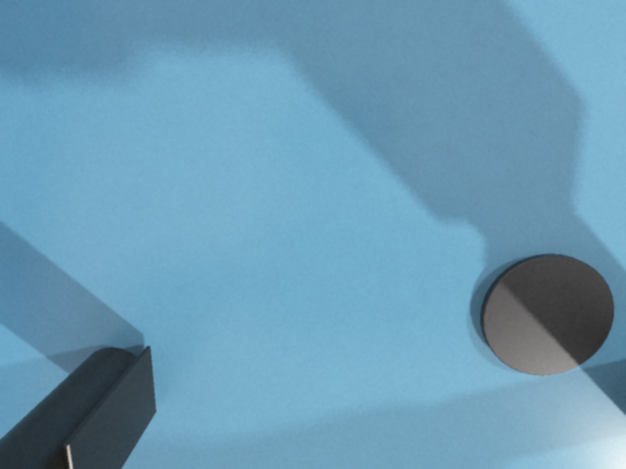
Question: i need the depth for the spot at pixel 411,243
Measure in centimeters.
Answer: I'd say 8.4 cm.

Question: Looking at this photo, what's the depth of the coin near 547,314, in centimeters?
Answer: Roughly 8.4 cm from the viewpoint.

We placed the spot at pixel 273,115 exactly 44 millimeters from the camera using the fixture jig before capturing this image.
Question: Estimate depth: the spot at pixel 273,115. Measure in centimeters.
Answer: No need to estimate: it's 4.4 cm.

